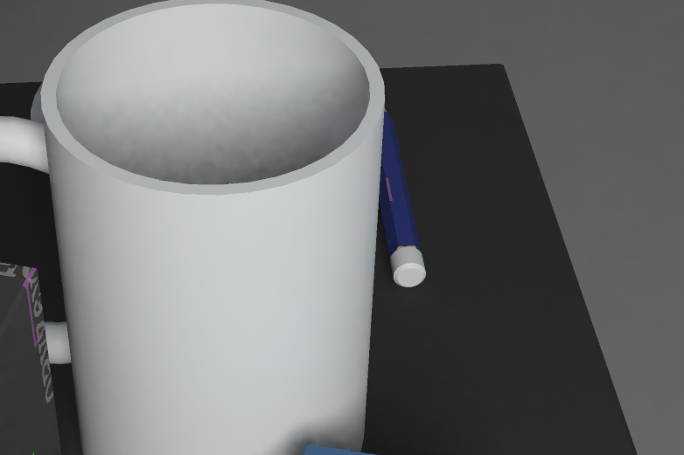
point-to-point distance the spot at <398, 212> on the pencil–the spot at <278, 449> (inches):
4.4
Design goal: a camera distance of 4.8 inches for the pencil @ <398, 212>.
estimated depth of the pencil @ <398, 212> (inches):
16.9
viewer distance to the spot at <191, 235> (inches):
11.5
